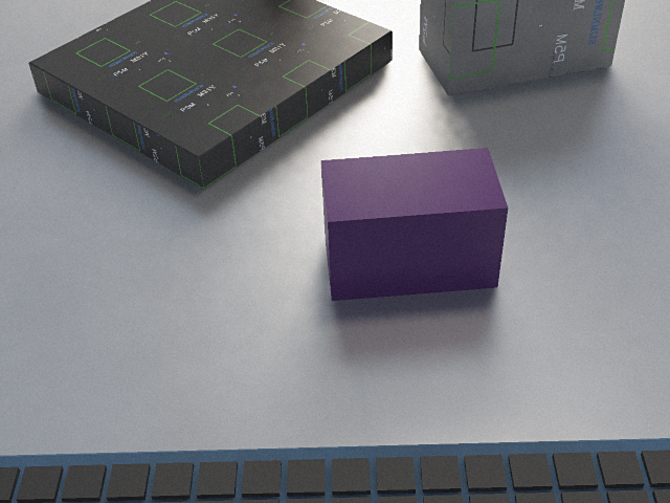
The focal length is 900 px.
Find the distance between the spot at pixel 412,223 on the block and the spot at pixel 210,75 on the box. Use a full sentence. The straight-line distance between the spot at pixel 412,223 on the block and the spot at pixel 210,75 on the box is 21.8 cm.
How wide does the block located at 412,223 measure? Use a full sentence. The true width of the block located at 412,223 is 9 cm.
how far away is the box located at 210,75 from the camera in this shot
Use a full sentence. The depth of the box located at 210,75 is 59.6 cm.
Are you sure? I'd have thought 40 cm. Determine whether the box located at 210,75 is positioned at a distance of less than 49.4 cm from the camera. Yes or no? no
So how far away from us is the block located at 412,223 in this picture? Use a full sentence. The block located at 412,223 is at a depth of 44.6 cm.
